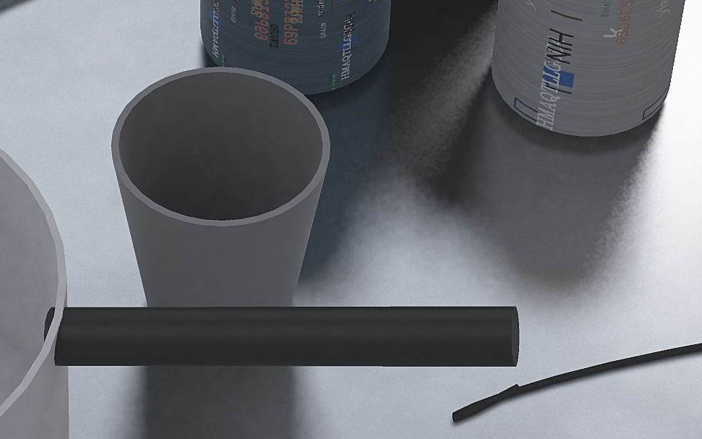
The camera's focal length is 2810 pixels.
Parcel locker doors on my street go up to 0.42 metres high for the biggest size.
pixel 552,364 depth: 1.17 metres.
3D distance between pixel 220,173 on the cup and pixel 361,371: 0.1 metres.
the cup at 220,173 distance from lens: 1.18 metres.
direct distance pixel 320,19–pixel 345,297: 0.13 metres.
